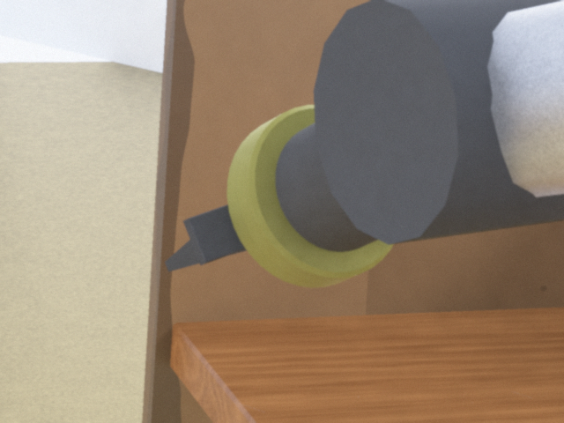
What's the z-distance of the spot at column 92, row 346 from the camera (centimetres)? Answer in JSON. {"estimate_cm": 382.2}
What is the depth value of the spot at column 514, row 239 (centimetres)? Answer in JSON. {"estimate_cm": 159.7}
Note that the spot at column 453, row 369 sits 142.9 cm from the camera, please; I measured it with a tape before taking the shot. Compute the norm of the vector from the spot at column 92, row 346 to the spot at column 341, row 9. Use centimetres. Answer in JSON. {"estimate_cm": 224.4}
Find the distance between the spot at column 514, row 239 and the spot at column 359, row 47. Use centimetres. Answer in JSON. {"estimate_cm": 54.8}
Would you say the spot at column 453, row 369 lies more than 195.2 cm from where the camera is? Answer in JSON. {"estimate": false}
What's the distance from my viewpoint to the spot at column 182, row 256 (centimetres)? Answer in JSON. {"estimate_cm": 120.5}
